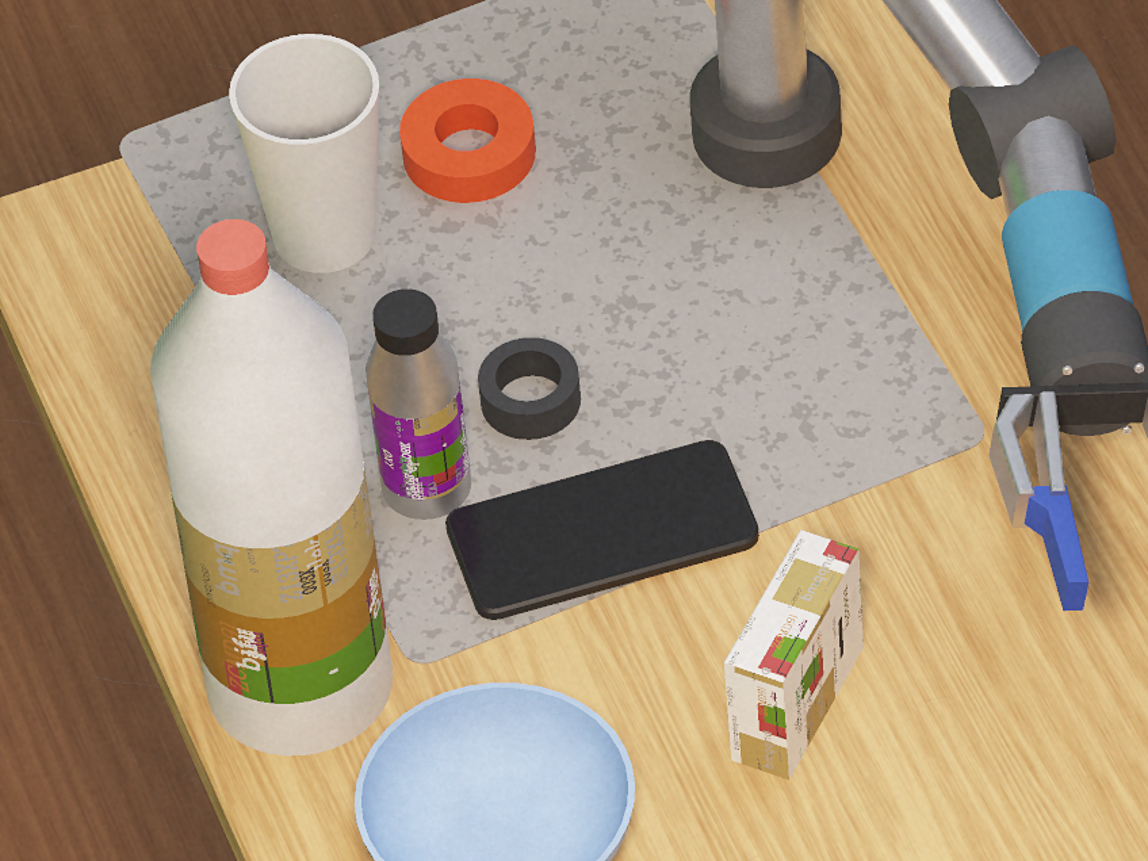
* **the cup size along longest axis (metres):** 0.12
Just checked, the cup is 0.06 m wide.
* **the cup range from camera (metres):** 2.99
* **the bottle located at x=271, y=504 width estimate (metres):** 0.08
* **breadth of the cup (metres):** 0.06
